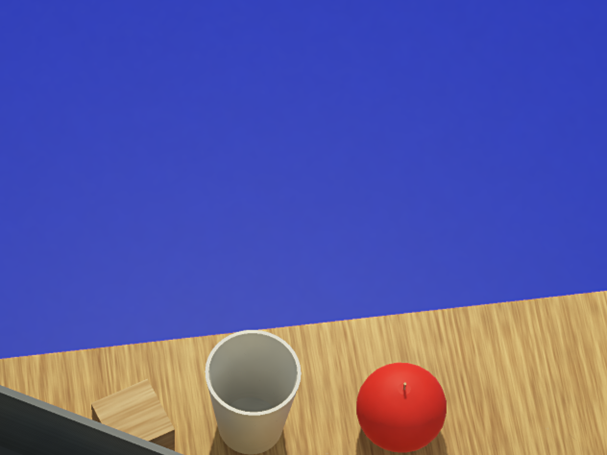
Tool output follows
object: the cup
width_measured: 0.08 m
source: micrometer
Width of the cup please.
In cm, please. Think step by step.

Real size = 8.0 cm, as given
Answer: 8.0 cm
